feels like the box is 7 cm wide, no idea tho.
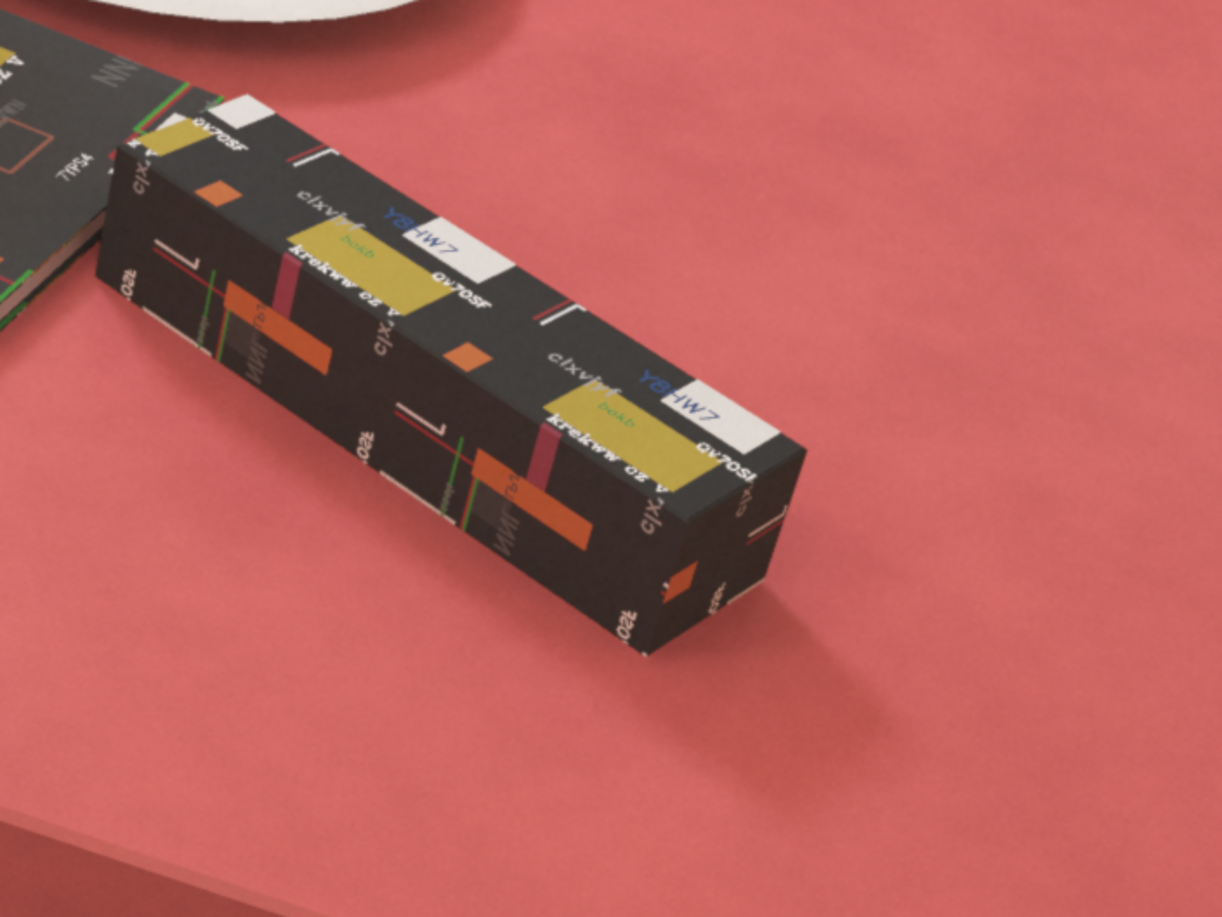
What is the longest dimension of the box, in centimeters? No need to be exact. 19 cm
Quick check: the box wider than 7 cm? nope
